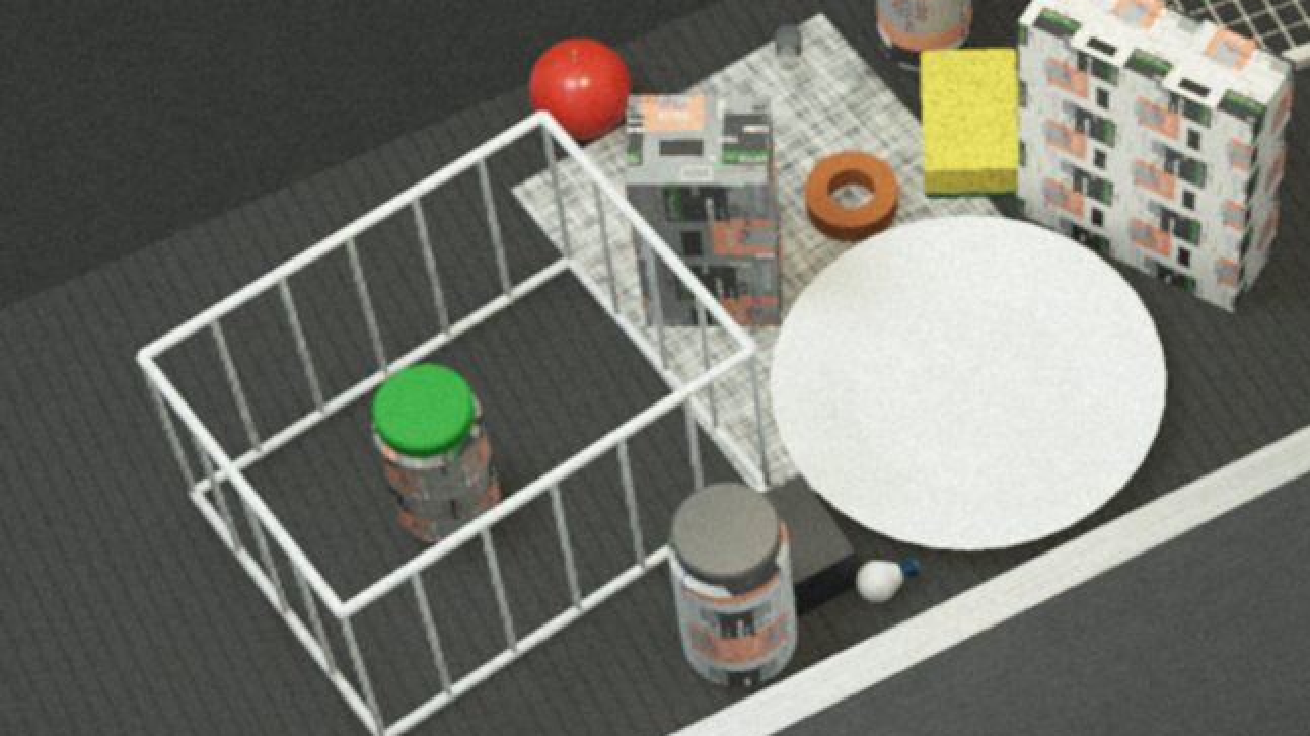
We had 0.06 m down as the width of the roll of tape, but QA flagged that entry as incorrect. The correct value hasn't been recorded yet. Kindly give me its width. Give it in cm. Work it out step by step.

Distance ≈ 233.2 cm
Endpoints: (806, 196), (897, 196)
Span in the image = 897 - 806 = 91 px
Focal length ≈ 3460 px
Physical span = distance * span in the image / focal length = 233.2 * 91 / 3460 = 6.1 cm
